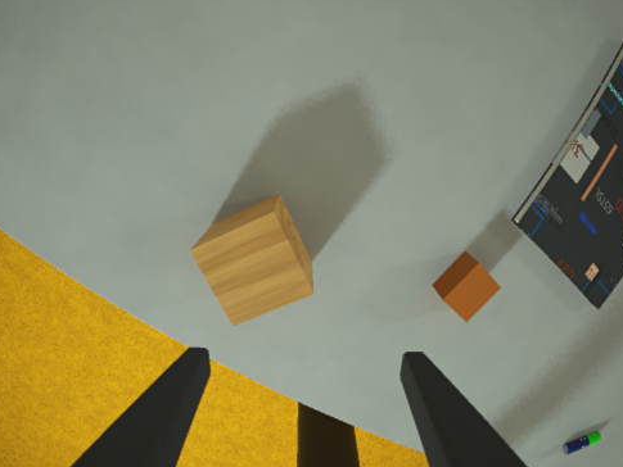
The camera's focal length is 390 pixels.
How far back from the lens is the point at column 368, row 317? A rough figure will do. Somewhere near 28 cm.
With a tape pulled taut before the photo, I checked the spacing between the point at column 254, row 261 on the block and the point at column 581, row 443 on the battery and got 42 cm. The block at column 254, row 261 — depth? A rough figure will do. 21 cm.
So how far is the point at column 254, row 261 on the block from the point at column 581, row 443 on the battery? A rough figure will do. Straight line: 42 cm.
